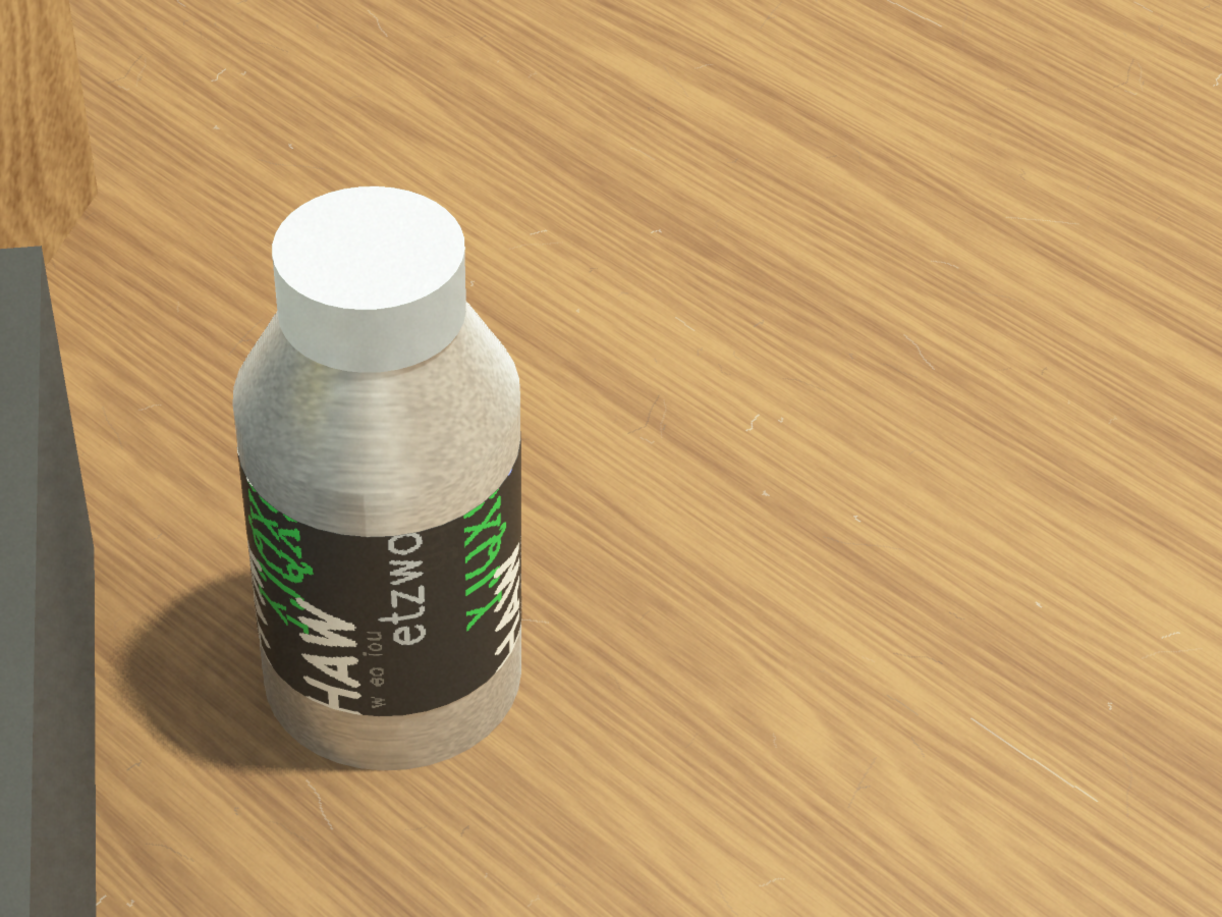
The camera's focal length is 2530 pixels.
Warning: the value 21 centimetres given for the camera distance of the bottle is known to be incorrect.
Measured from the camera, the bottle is 40 centimetres away.
